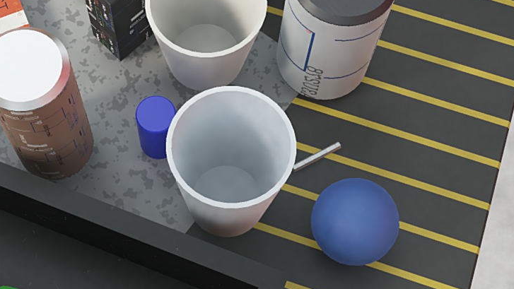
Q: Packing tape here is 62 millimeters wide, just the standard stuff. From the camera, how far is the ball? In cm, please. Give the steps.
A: Real span ≈ 5.5 cm
Opposite edges: (311, 221), (399, 221)
Span in pixels = 399 - 311 = 88 px
Focal length ≈ 930 px
Distance = focal length * real span / span in pixels = 930 * 5.5 / 88 = 58.1 cm
